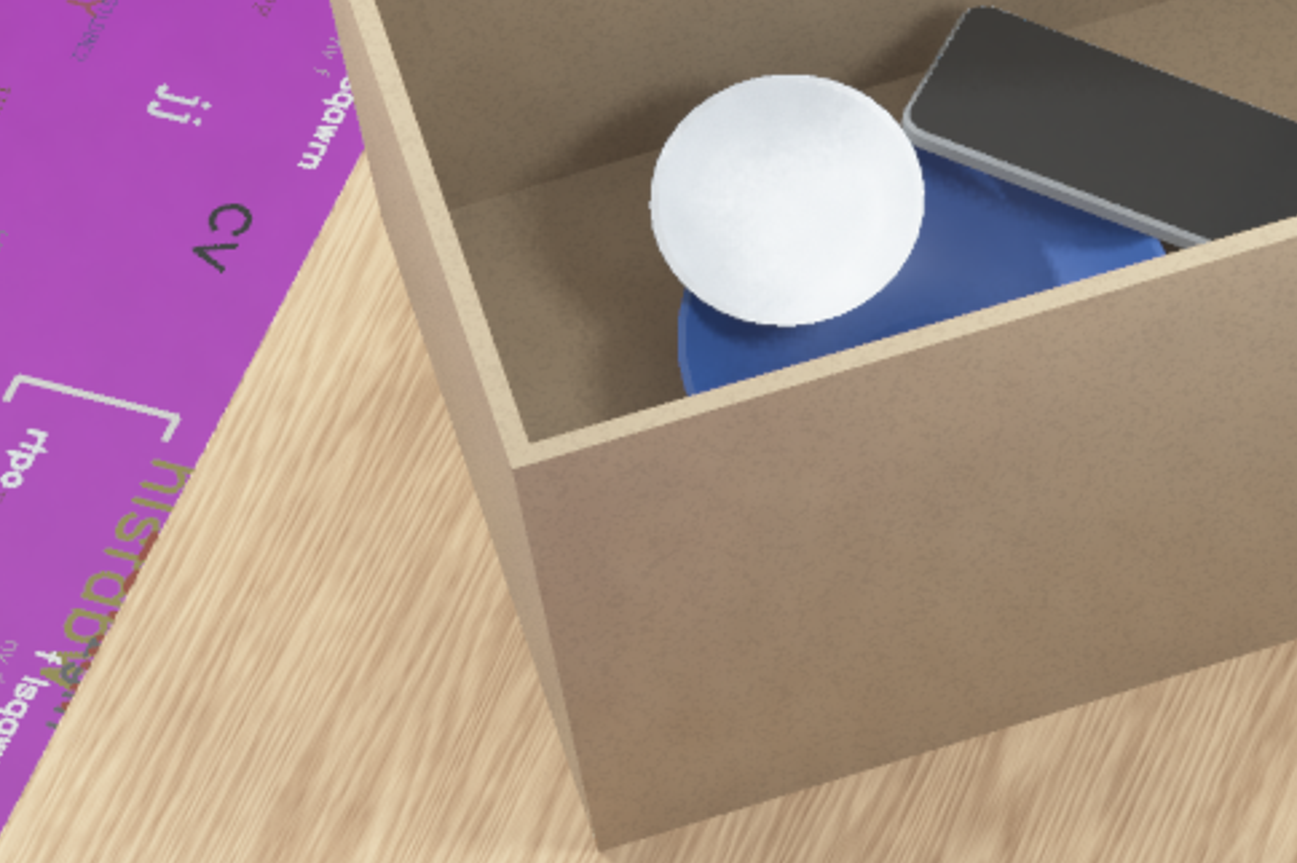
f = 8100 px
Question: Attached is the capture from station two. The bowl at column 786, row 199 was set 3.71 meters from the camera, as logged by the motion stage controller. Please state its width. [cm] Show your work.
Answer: Distance from the camera ≈ 371.0 cm (given)
Opposite edges: (652, 199), (923, 199)
Size in pixels = 923 − 652 = 271 px
Physical size = distance from the camera × size in pixels / focal length = 371.0 × 271 / 8100 = 12.4 cm
